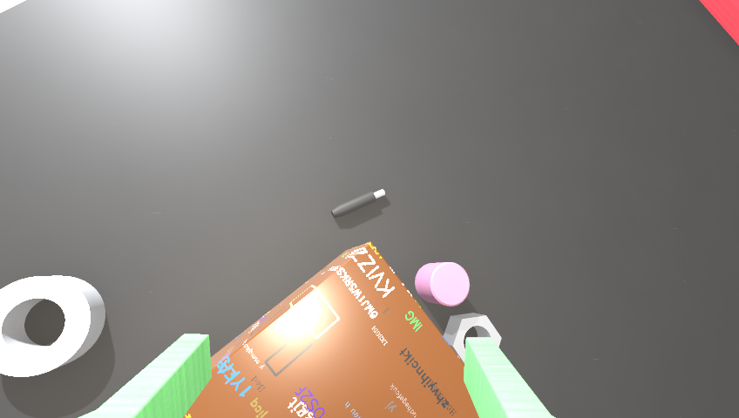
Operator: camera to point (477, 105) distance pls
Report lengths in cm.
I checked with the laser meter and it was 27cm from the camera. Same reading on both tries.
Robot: 27 cm
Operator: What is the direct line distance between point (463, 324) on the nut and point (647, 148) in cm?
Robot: 24.6 cm
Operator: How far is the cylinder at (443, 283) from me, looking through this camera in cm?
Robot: 20.7 cm
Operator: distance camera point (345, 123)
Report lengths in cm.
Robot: 24 cm
